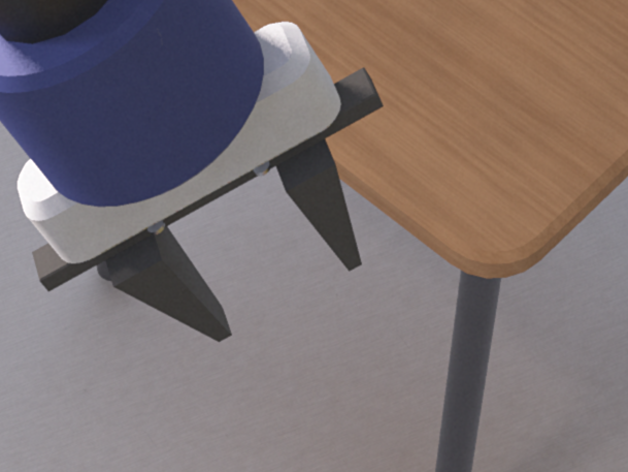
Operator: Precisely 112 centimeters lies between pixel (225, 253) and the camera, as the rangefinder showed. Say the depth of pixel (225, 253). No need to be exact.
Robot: 112 centimeters
